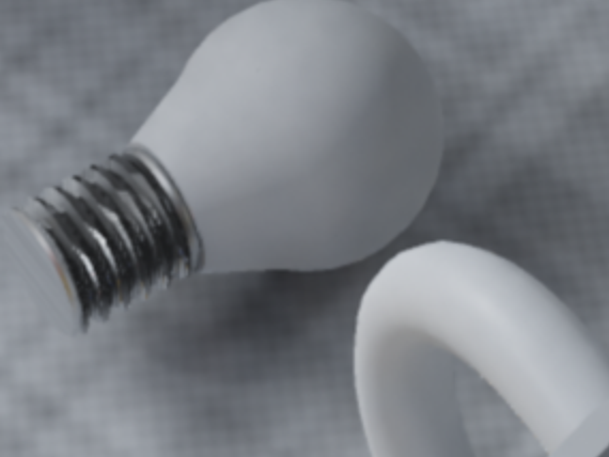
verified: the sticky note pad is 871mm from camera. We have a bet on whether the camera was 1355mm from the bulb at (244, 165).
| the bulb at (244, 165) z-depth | 308mm |
